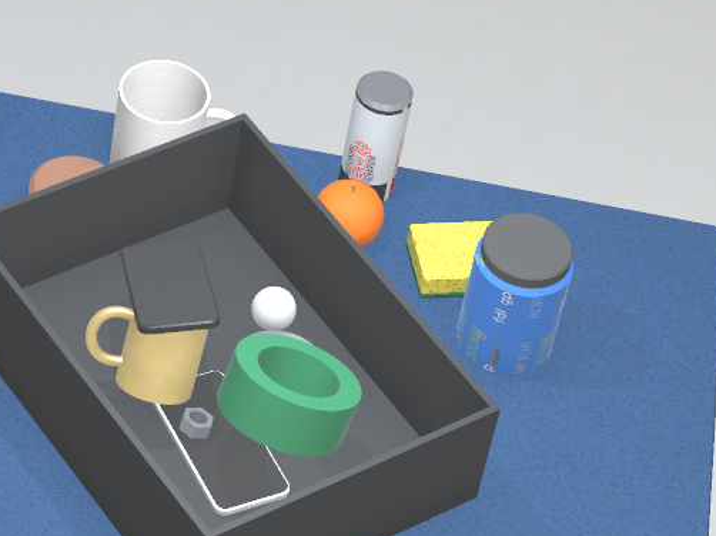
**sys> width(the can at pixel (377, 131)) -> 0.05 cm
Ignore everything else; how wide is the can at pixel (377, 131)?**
It looks closer to 0.05 m, so I'd double-check that 0.05 cm.

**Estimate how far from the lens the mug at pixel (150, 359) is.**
3.02 m.

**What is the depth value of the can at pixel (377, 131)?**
3.21 m.

